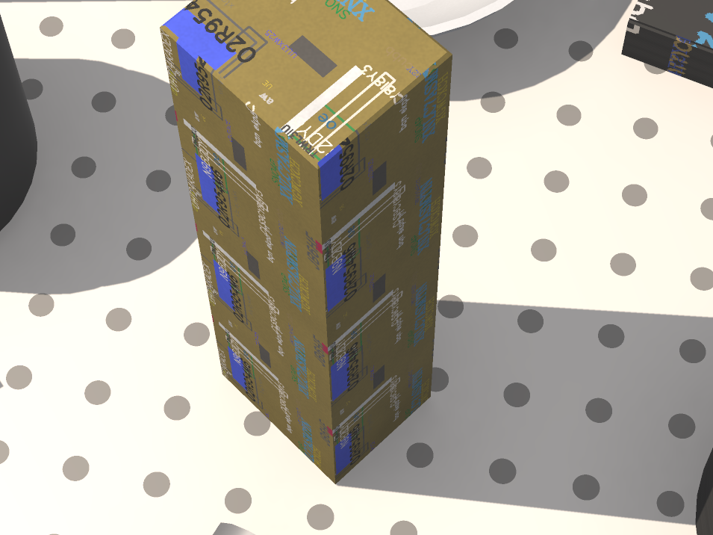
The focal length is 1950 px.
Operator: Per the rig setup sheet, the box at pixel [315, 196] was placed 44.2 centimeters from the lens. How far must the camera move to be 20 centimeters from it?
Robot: 24.2 centimeters
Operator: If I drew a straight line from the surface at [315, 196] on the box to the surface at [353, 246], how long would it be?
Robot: 3.9 centimeters
